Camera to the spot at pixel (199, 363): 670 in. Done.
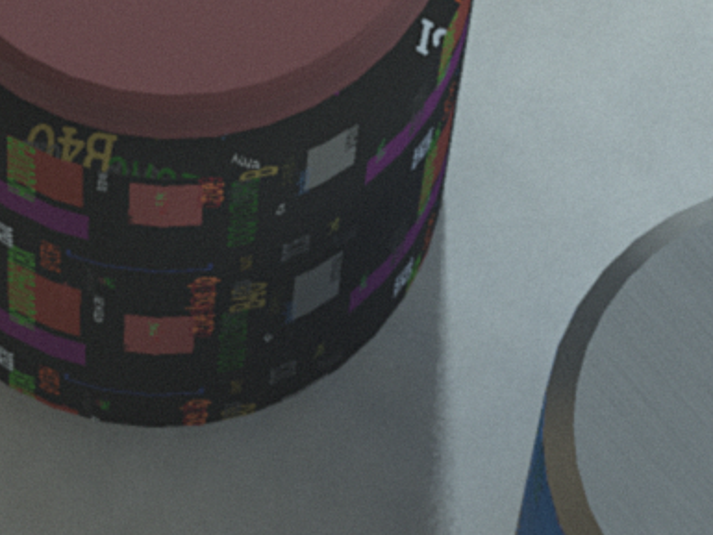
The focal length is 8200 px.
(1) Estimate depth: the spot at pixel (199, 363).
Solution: About 47.5 in, going by the photo. Is 670 in a typo?
